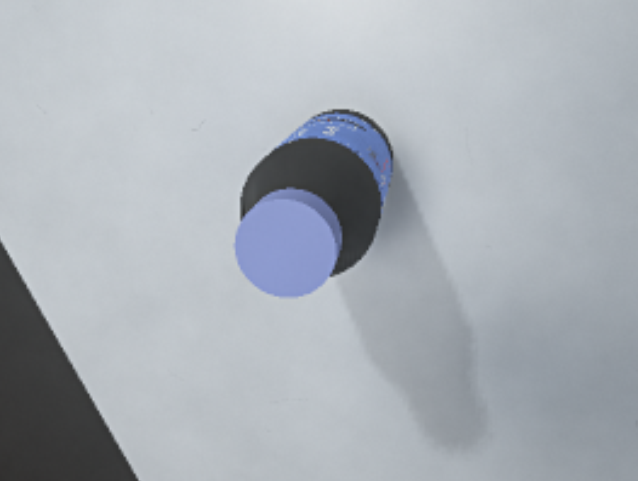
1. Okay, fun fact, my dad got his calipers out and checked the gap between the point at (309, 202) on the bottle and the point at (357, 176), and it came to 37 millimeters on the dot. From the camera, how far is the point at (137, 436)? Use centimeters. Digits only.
42.3
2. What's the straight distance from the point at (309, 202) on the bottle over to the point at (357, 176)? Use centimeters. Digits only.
3.7
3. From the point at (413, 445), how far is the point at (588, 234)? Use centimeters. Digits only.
14.3
